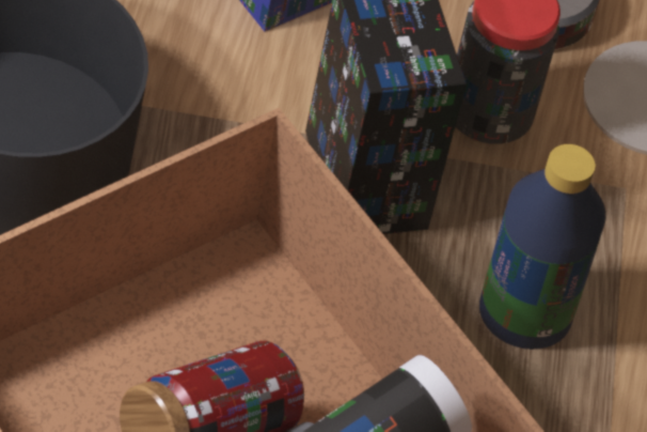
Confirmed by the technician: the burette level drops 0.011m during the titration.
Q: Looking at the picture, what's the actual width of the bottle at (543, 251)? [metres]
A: 0.06m
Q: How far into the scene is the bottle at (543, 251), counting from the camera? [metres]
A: 2.17m
